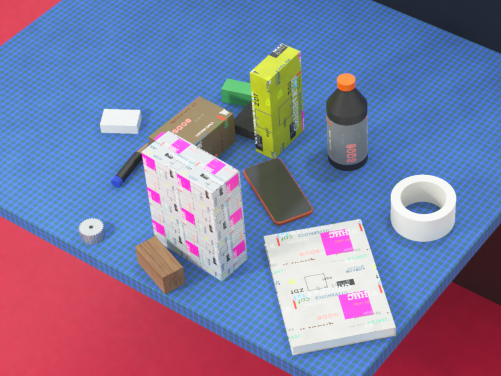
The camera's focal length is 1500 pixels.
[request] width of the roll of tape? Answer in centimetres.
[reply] 10 cm or so.
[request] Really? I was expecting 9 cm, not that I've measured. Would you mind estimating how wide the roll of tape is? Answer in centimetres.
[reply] Close to 10 cm.
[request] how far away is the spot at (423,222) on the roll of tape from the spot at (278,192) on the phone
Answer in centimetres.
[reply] approx 27 cm
